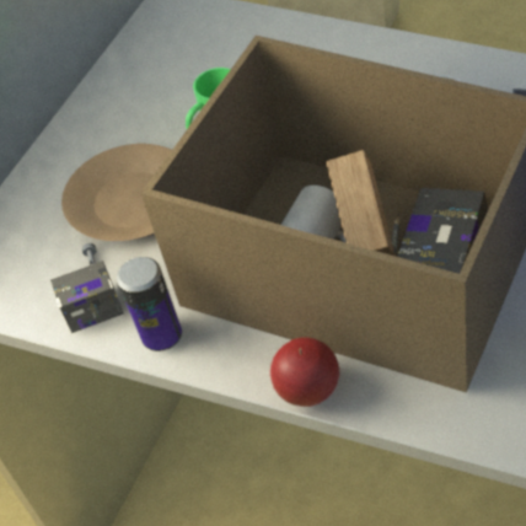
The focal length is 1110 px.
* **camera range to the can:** 1.33 m
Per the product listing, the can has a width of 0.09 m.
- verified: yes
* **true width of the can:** 0.09 m
